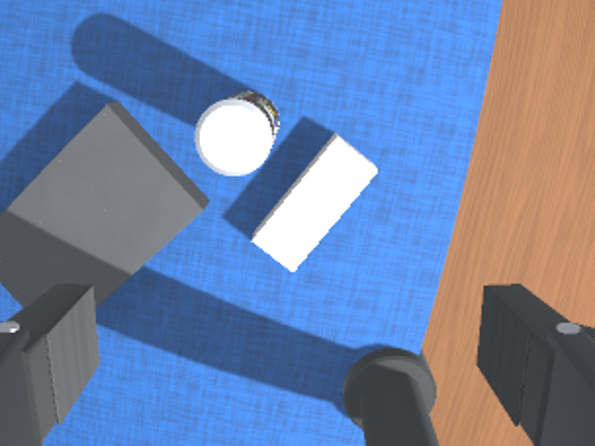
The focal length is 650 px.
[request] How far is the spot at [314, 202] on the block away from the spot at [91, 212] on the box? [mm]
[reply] 193
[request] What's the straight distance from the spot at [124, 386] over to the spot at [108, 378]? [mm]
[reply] 18
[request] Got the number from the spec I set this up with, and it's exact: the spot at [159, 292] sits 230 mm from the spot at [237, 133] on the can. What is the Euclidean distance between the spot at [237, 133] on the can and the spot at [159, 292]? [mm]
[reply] 230
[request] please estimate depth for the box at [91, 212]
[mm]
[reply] 538
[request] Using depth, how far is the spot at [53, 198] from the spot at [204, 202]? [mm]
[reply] 133
